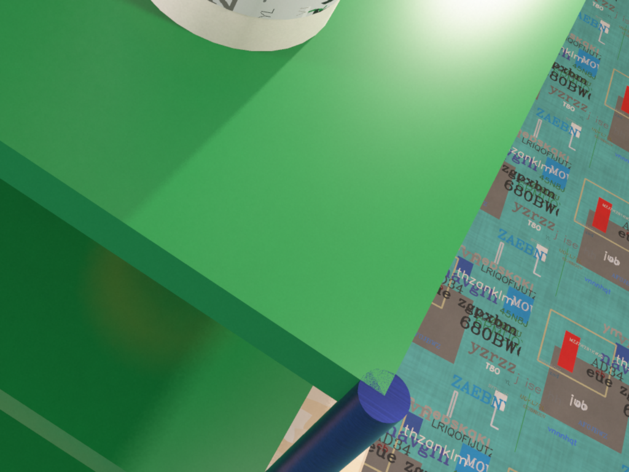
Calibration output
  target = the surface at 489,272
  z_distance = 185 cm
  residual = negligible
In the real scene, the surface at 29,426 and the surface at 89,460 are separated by 2.6 cm, point to point.
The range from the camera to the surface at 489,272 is 185 cm.
